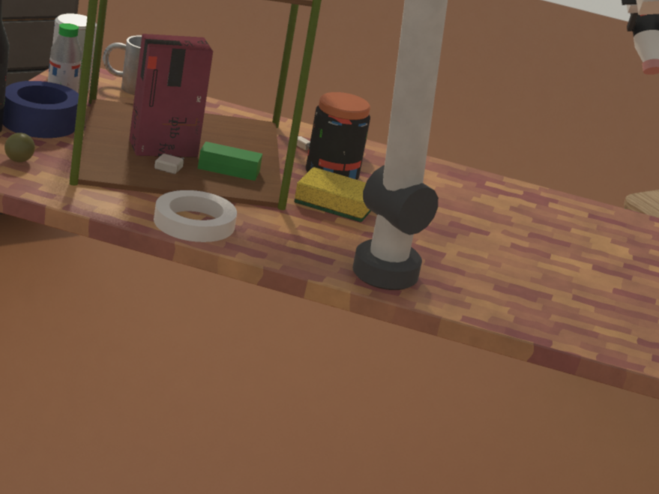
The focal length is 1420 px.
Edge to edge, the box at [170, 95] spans 0.3 ft.
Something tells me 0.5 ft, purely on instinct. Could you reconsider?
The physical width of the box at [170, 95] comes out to 0.3 ft.
